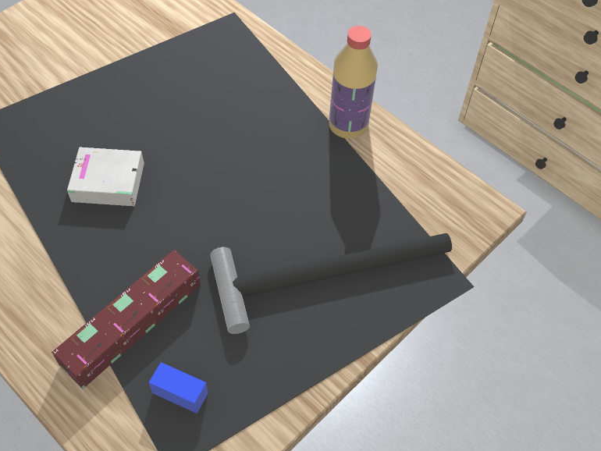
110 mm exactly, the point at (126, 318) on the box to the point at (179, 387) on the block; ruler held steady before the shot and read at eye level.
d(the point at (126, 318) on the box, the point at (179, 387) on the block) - 110 mm.
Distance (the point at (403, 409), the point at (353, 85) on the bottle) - 933 mm.
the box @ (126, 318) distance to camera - 939 mm.
